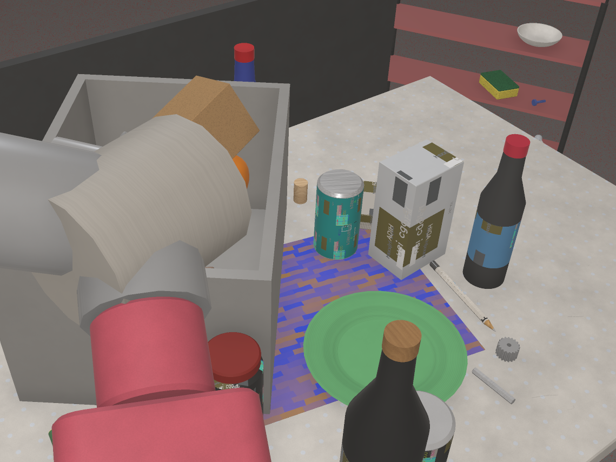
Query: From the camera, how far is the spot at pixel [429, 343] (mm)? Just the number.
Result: 999
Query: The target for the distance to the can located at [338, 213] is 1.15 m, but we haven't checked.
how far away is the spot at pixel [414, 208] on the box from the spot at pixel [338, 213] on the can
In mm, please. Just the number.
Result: 110
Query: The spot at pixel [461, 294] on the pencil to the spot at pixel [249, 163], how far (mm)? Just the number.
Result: 365
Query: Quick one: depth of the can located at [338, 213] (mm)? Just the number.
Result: 1062
